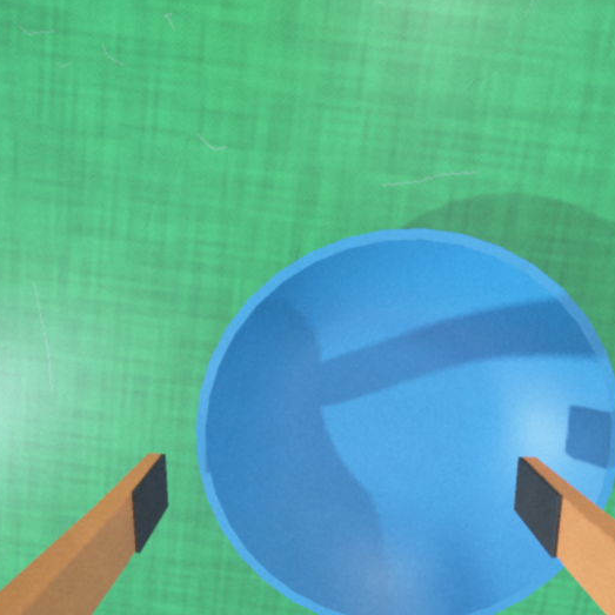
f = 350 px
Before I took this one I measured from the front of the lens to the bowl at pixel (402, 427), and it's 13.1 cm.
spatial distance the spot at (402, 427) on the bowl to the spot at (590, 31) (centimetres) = 15
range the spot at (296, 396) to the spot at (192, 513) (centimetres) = 6.6
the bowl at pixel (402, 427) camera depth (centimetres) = 13.1
